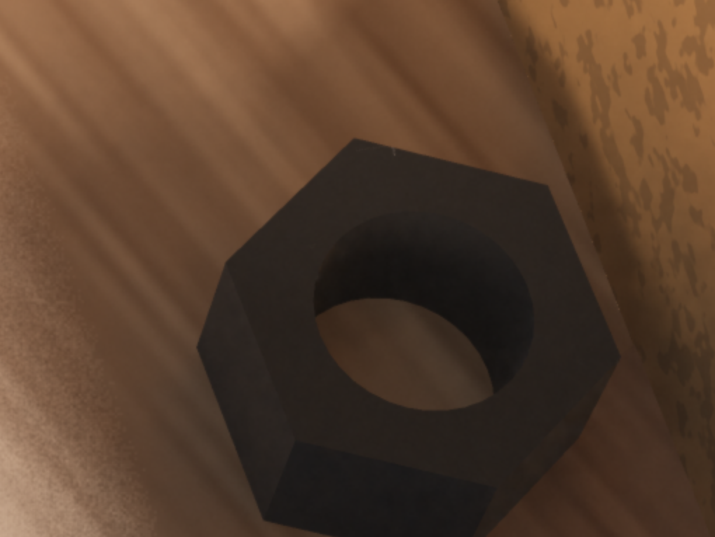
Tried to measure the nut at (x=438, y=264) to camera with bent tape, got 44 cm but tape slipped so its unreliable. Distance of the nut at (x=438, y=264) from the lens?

Estimated at 49.3 cm.

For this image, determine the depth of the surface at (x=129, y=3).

Roughly 51.4 cm.

